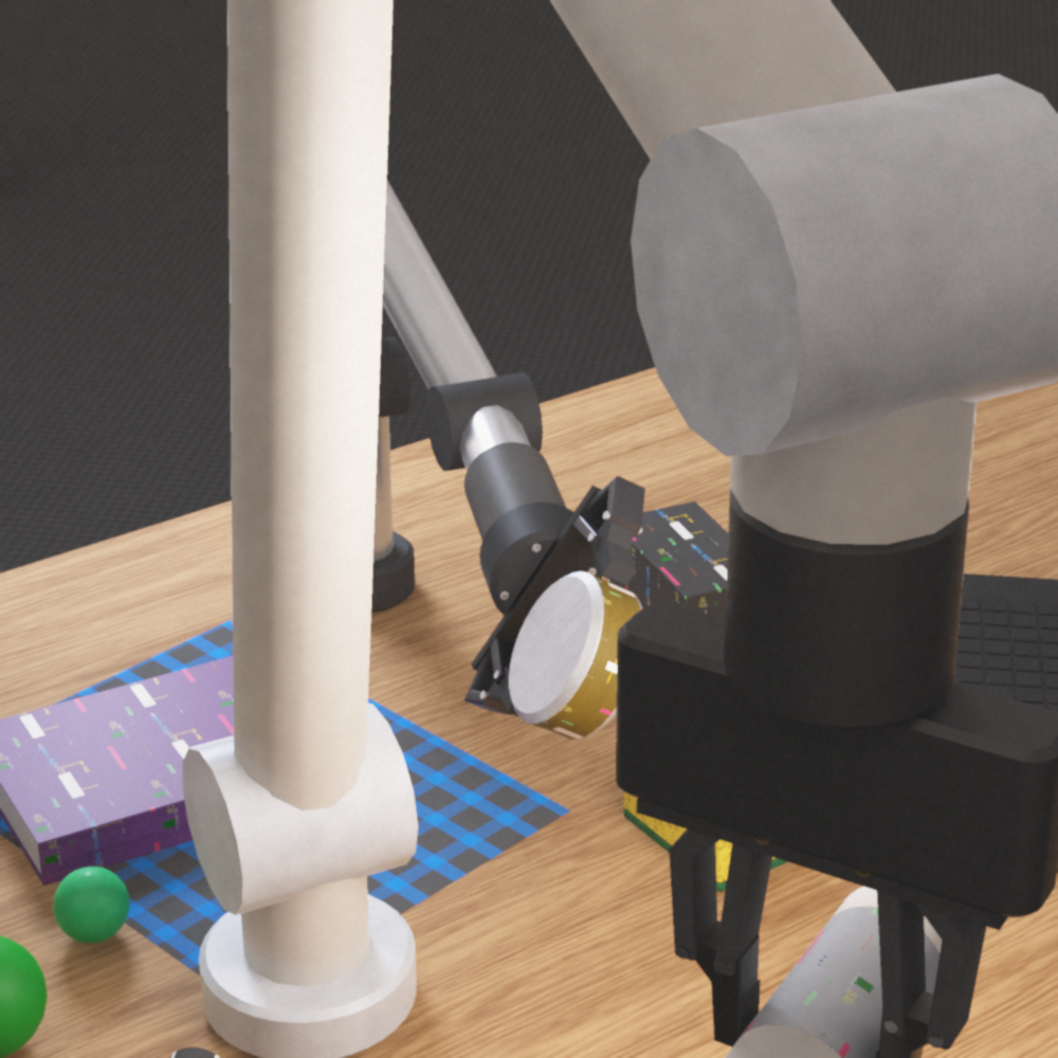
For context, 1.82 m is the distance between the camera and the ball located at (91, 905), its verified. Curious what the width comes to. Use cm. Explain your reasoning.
Depth ≈ 182.0 cm (given)
Edge pixels: (53, 904), (128, 904)
Apparent size = 128 − 53 = 75 px
Focal length ≈ 2440 px
Actual size = depth × apparent size / focal length = 182.0 × 75 / 2440 = 5.6 cm
